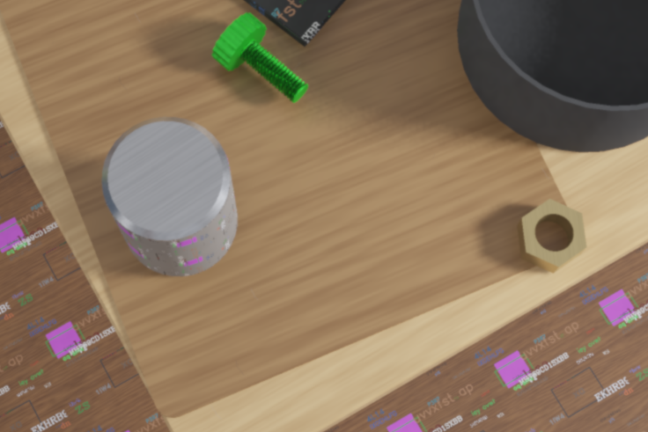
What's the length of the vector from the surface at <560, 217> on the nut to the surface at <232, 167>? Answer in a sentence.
A straight line from the surface at <560, 217> on the nut to the surface at <232, 167> would be 0.213 m long.
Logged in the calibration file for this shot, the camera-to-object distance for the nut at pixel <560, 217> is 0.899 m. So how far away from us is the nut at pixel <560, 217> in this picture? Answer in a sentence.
Relative to the camera, the nut at pixel <560, 217> sits at a depth of 0.899 m.
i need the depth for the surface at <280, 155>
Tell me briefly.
The surface at <280, 155> is at a depth of 0.921 m.
